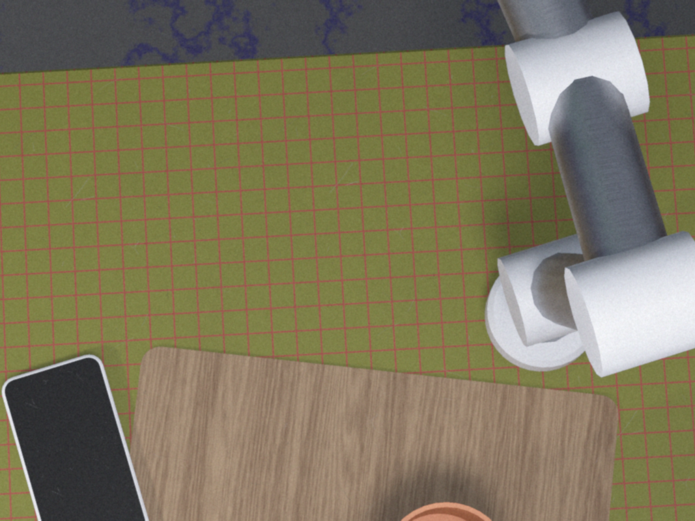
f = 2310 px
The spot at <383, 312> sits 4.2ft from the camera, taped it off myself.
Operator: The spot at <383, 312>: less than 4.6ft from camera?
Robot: yep
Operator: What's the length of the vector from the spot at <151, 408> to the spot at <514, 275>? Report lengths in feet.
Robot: 0.8ft
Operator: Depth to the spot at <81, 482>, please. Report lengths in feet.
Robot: 4.1ft
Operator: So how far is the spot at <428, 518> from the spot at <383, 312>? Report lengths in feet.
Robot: 0.4ft
